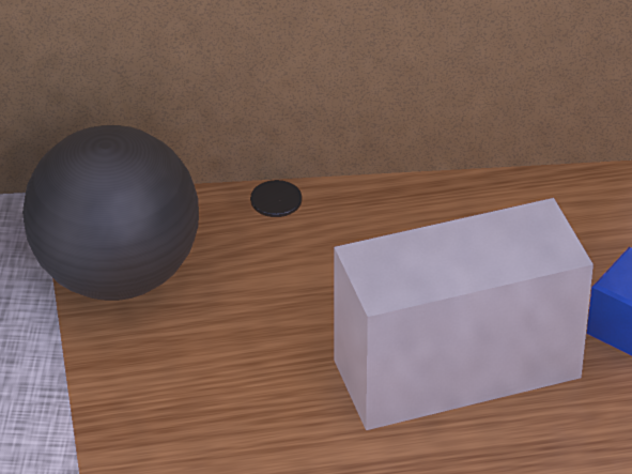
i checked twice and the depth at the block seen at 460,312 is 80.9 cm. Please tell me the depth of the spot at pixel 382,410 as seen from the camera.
83.1 cm

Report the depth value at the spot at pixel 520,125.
92.7 cm

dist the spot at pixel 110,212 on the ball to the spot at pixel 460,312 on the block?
13.5 cm

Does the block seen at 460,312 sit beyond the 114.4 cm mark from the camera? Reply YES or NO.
NO

